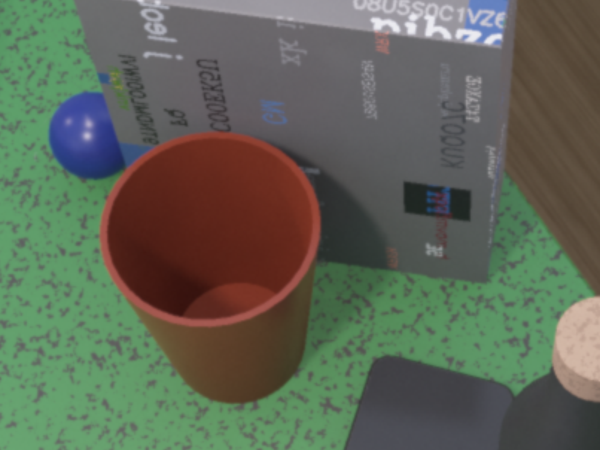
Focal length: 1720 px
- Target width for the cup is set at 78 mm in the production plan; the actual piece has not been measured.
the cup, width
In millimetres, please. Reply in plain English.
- The true width of the cup is 88 mm.
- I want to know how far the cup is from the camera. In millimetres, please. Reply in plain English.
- Relative to the camera, the cup sits at a depth of 803 mm.
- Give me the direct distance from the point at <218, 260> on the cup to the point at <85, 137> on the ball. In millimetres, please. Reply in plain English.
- The distance from the point at <218, 260> on the cup to the point at <85, 137> on the ball is 88 mm.
